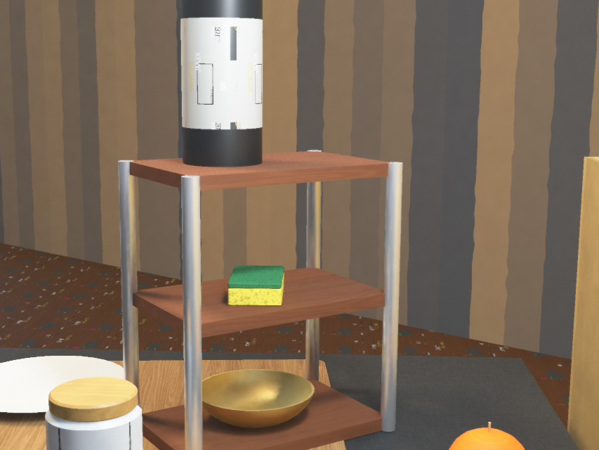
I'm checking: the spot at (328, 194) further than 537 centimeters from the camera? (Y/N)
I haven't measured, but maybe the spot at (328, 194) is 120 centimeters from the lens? N
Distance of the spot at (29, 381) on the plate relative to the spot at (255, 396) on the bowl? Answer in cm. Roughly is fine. 32
